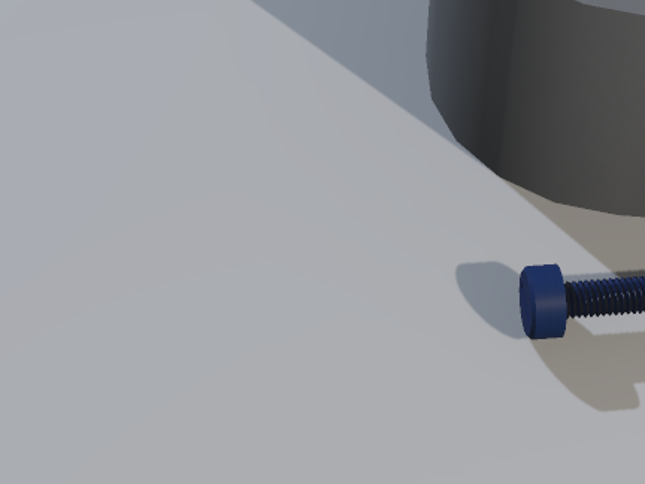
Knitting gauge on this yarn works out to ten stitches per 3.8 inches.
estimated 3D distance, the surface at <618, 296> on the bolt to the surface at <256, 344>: 2.2 inches
